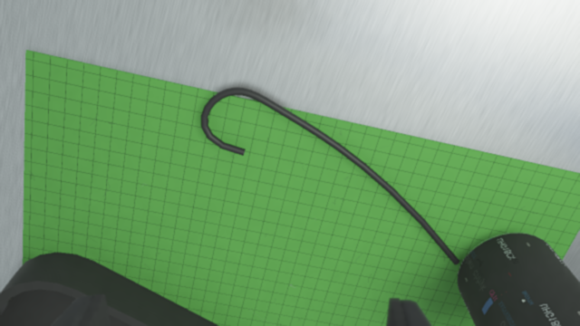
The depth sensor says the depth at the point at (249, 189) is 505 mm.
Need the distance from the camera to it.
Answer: 505 mm
